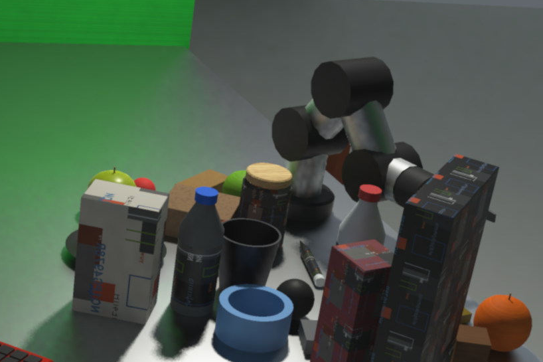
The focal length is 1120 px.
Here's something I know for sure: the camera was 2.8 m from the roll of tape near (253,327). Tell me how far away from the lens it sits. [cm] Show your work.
Distance = 280.0 cm (your figure)
No estimate is needed, so the answer is 280.0 cm.
